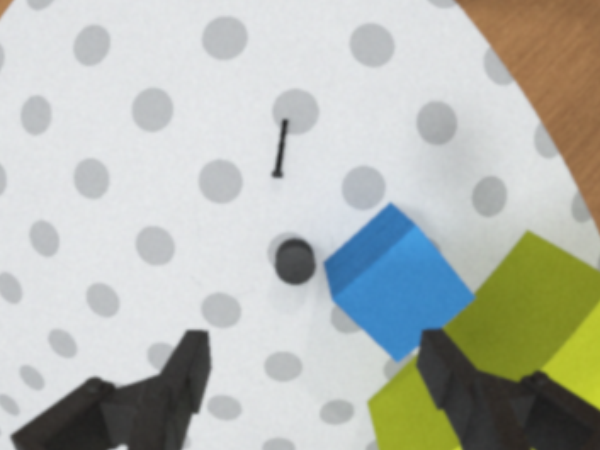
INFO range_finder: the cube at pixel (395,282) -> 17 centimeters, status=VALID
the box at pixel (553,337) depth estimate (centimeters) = 15.3
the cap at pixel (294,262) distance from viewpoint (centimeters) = 20.2
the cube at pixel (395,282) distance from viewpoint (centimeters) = 17
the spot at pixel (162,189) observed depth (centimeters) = 20.5
